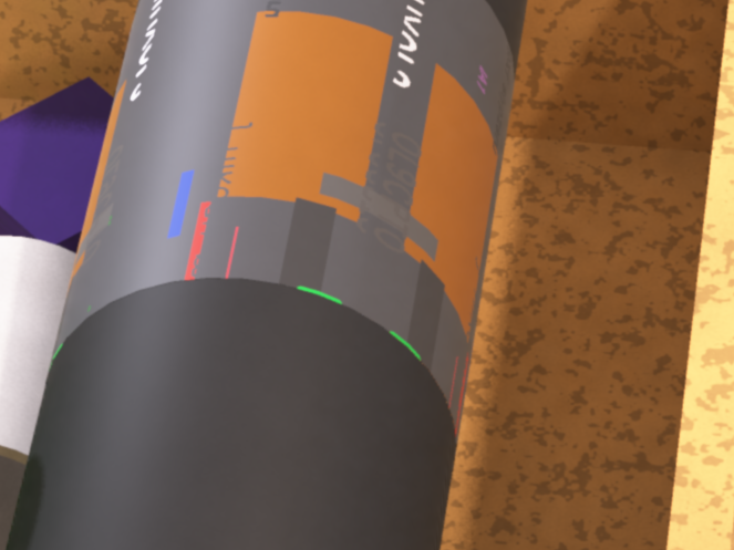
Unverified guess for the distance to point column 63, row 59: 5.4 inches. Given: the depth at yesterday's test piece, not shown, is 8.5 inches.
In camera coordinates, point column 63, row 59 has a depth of 49.9 inches.
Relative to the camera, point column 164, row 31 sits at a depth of 44 inches.
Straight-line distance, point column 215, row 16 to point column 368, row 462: 5.2 inches.
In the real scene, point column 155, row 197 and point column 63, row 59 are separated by 8.1 inches, point to point.
